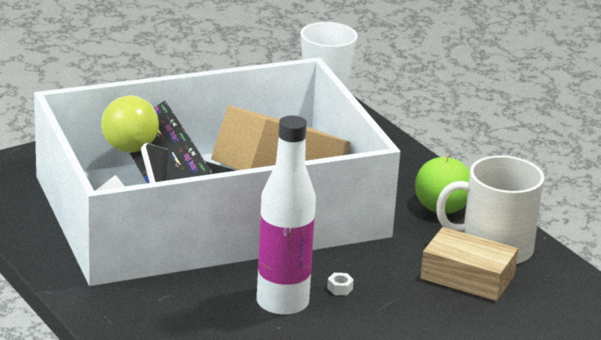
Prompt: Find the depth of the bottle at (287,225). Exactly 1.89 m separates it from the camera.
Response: 1.89 m.

